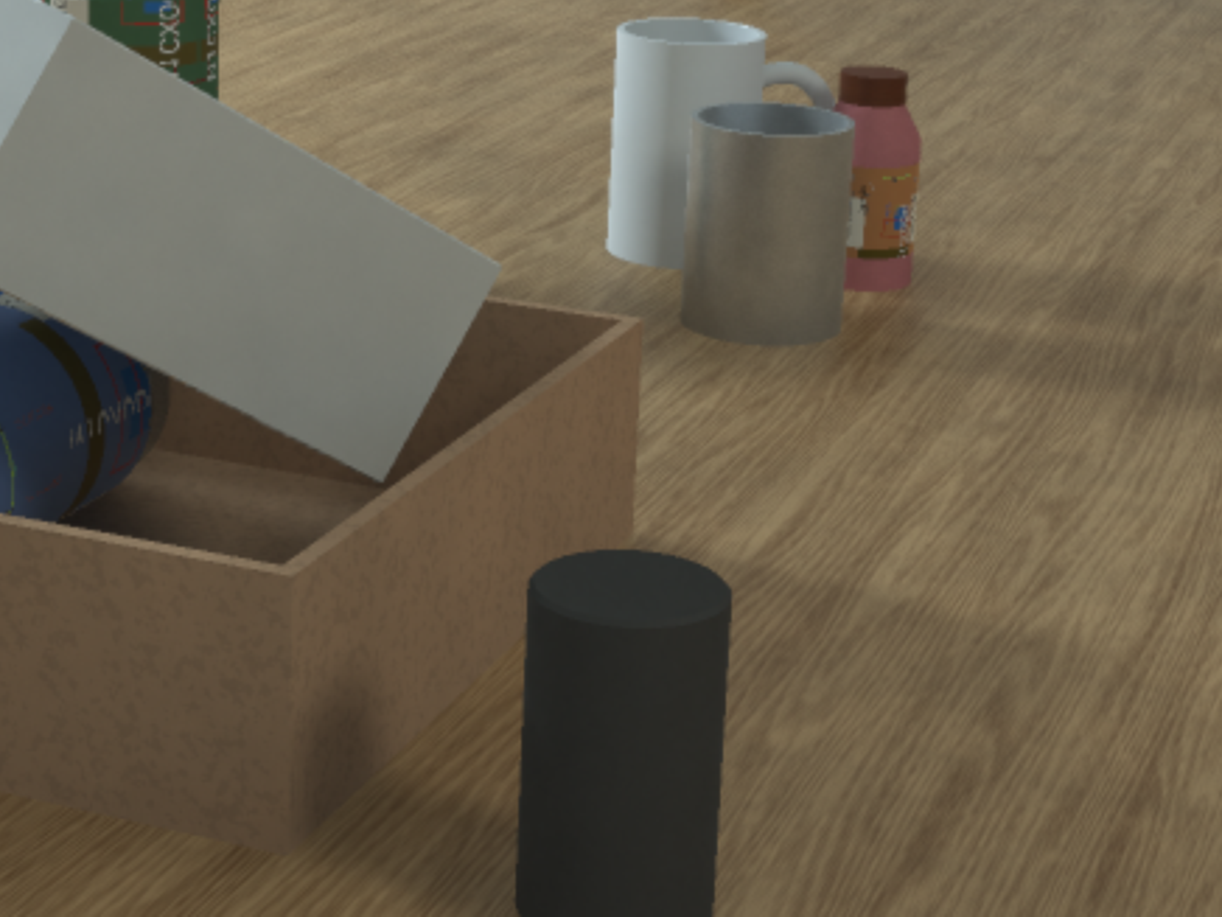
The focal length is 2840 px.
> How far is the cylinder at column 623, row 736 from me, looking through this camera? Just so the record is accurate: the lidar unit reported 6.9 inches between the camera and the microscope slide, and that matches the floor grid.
about 25.9 inches
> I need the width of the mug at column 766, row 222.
about 2.6 inches
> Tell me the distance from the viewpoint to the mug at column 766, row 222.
about 45.6 inches
